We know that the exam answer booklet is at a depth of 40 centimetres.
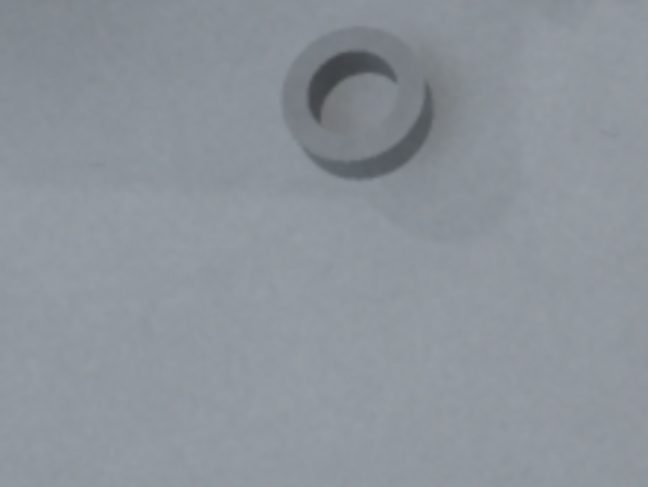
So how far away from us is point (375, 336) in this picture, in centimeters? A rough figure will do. The camera sees point (375, 336) at a depth of 37 centimetres.
